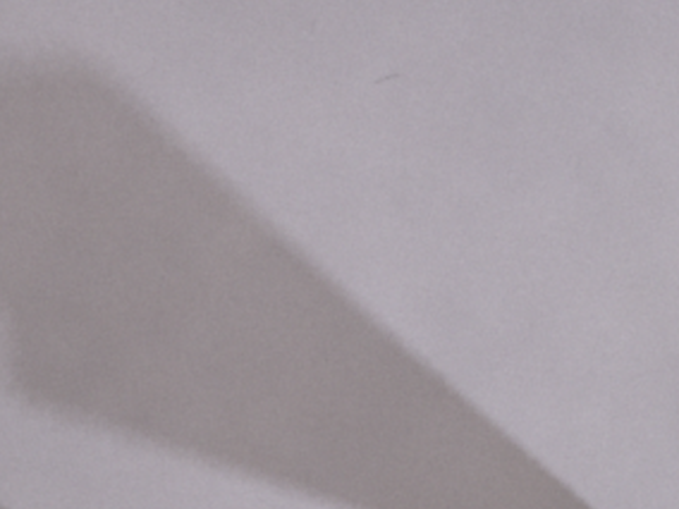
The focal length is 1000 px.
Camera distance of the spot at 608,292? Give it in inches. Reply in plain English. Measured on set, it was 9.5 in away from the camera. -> The camera is 9.5 in from the spot at 608,292.
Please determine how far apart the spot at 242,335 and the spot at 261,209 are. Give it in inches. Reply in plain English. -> I get 1.2 in.
